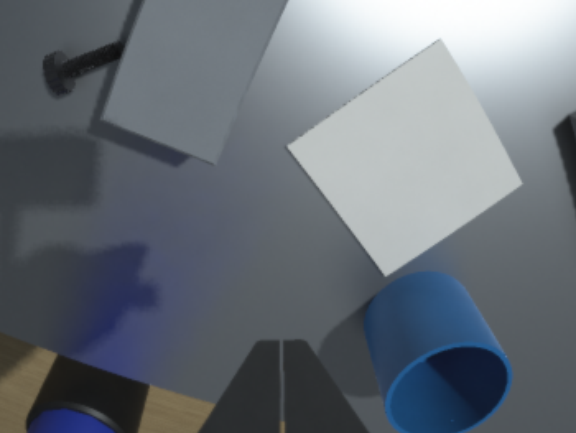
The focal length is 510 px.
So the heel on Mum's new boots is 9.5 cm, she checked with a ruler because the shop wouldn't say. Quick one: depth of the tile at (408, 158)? 28.7 cm
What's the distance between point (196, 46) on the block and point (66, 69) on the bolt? 9.3 cm
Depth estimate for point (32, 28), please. 24.9 cm
